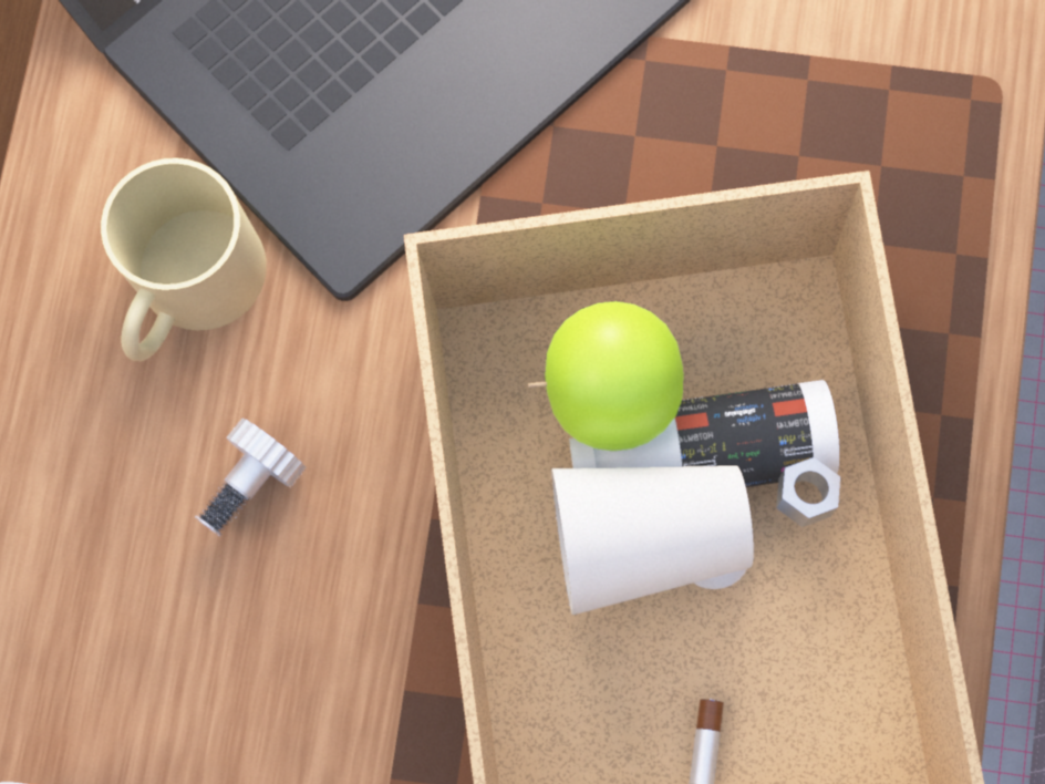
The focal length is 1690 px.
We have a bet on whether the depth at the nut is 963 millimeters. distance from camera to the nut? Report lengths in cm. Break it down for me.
Physical size: about 3.7 cm
Edges: (782, 472), (834, 512)
Size in pixels = sqrt((834 - 782)^2 + (512 - 472)^2) = 66 px
Distance from the camera = focal length * physical size / size in pixels = 1690 * 3.7 / 66 = 94.7 cm
